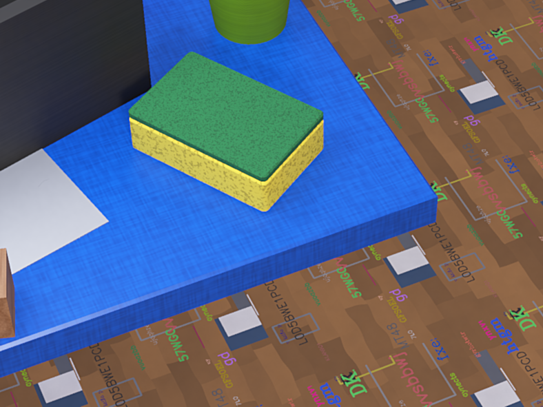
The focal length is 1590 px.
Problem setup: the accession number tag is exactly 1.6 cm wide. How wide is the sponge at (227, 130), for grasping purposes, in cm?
Around 7.7 cm, I'd say.

